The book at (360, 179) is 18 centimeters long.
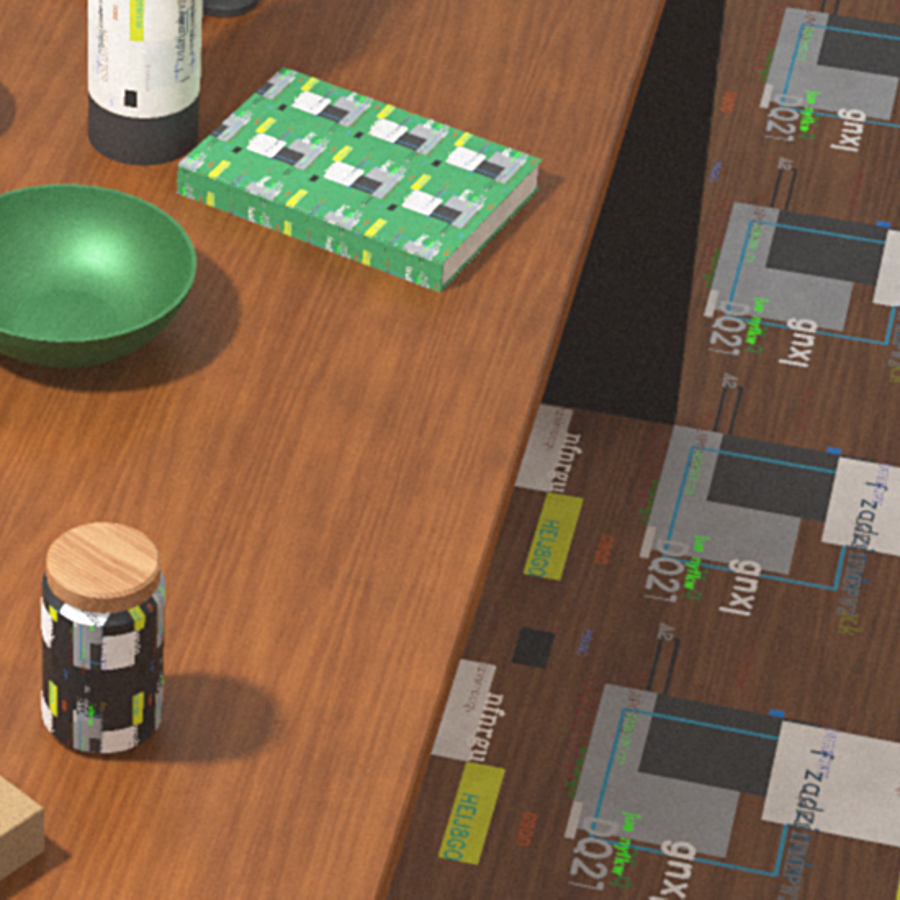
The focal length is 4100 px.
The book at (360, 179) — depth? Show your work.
True size ≈ 18.0 cm (your figure)
Edge pixels: (221, 125), (500, 229)
Size in the image = √((500 - 221)² + (229 - 125)²) = 298 px
Depth = focal length · true size / size in the image = 4100 · 18.0 / 298 = 247.7 cm
